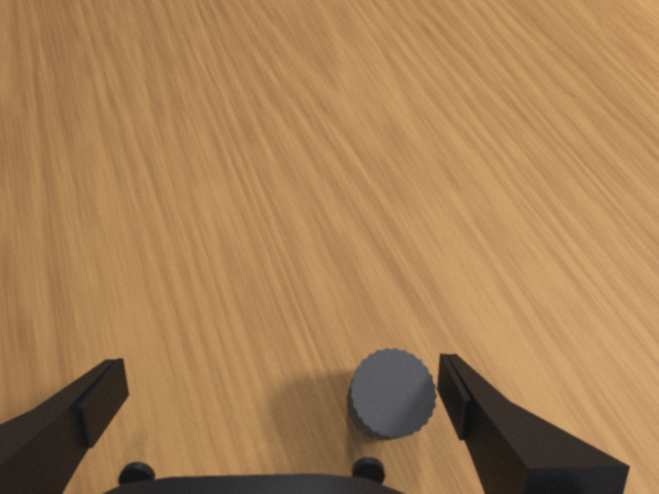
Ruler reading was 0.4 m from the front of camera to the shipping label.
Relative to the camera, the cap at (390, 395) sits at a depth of 0.11 m.
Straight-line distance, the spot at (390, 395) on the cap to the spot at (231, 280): 0.07 m.
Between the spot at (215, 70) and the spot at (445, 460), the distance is 0.19 m.
